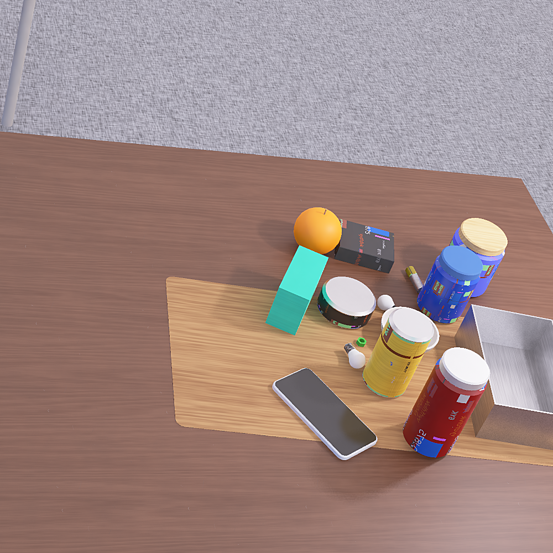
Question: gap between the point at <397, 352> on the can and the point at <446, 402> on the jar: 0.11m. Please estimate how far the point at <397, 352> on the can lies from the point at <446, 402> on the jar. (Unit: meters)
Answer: 0.11

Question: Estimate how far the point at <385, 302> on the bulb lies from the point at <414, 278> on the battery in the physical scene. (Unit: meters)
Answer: 0.1

